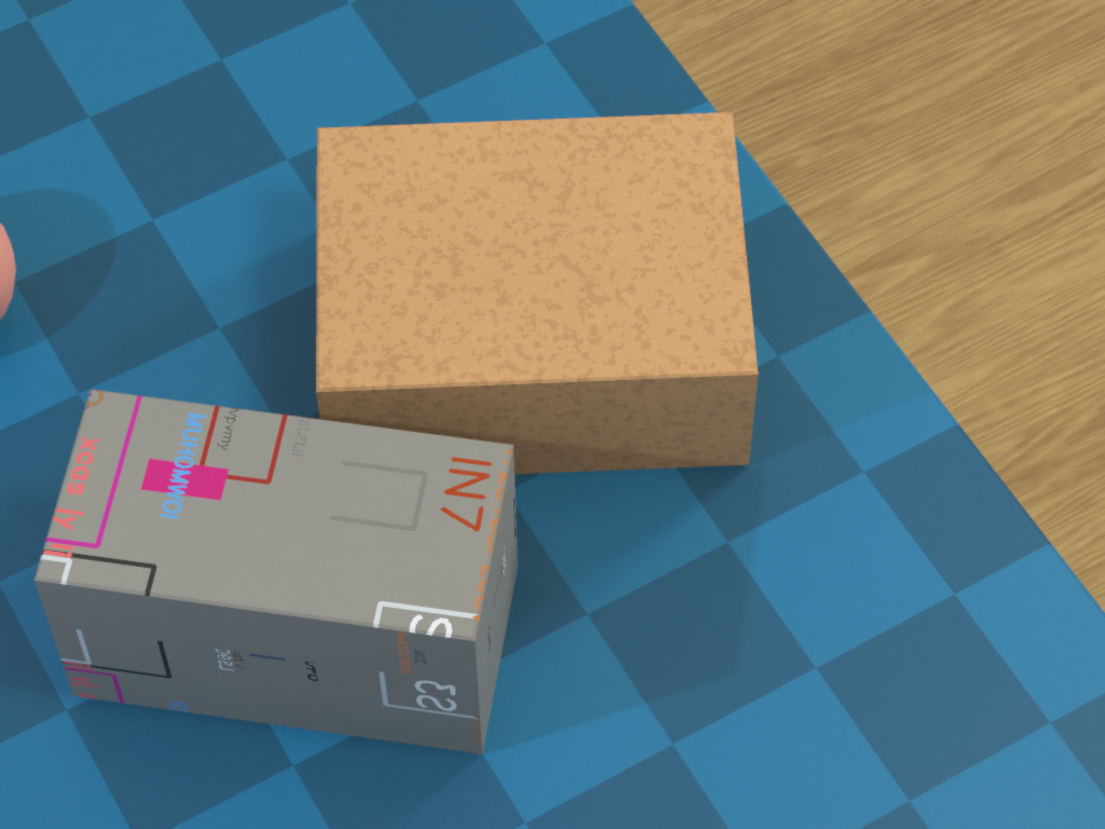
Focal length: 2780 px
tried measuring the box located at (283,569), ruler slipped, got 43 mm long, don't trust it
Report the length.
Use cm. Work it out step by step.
Distance from the camera ≈ 81.0 cm
Edges: (47, 535), (511, 601)
Span in pixels = √((511 − 47)² + (601 − 535)²) = 469 px
Actual span = distance from the camera × span in pixels / focal length = 81.0 × 469 / 2780 = 13.7 cm
